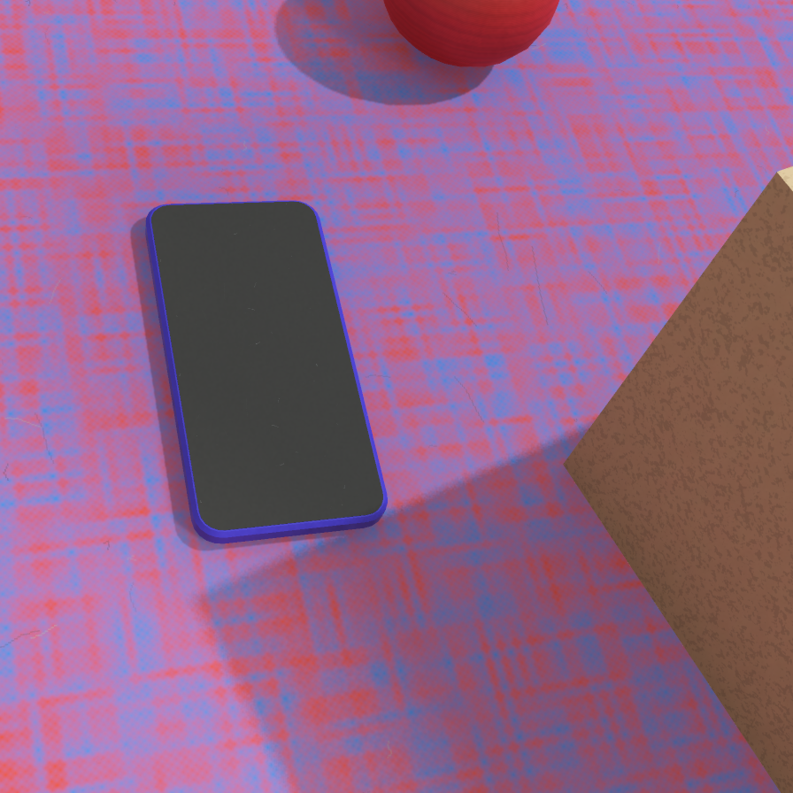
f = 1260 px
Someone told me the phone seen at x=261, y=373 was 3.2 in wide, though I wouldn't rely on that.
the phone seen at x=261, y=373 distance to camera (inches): 18.3
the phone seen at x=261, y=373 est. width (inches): 2.7
